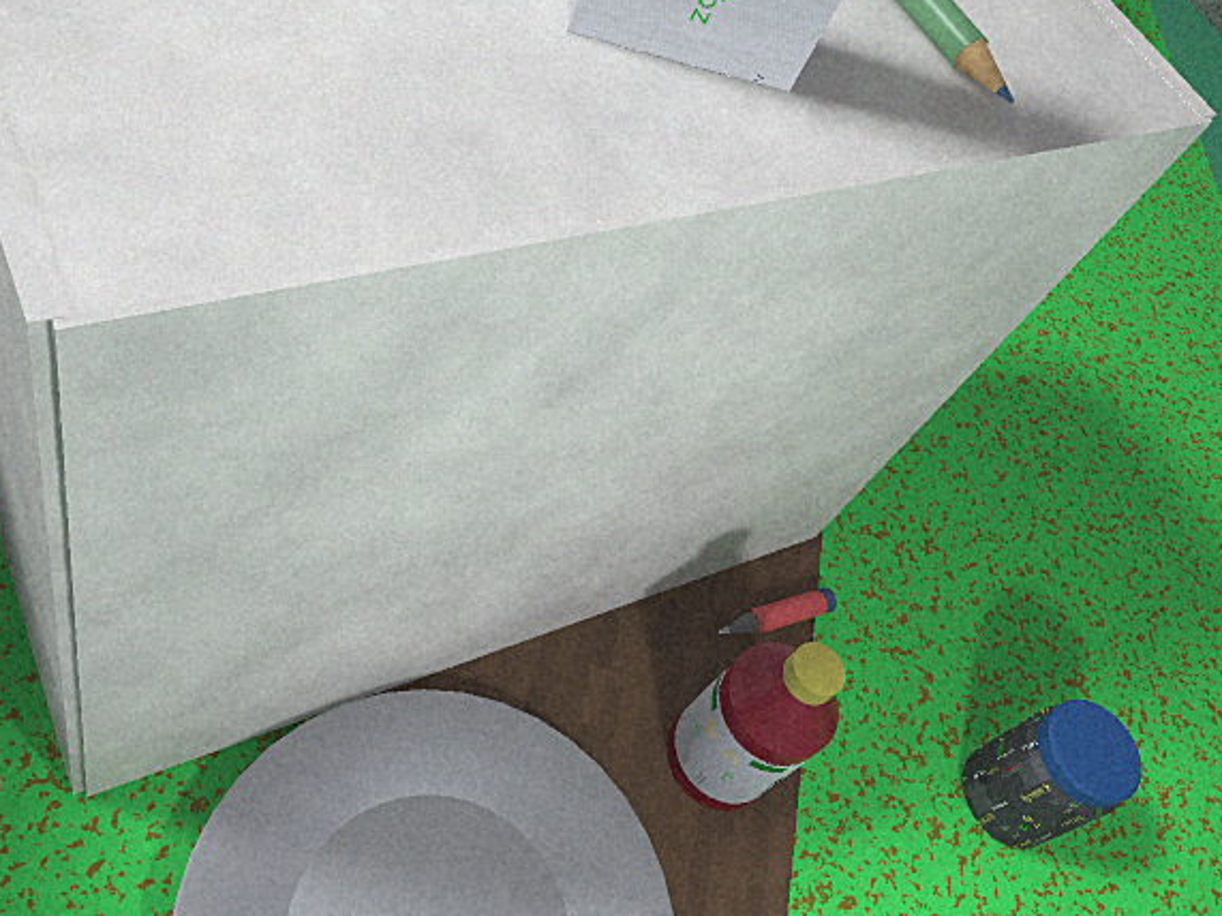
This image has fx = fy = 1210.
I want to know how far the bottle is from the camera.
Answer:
64.9cm
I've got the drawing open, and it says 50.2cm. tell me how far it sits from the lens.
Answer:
50.2cm
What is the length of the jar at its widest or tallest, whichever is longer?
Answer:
8.4cm
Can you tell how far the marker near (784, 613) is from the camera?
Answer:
61.9cm
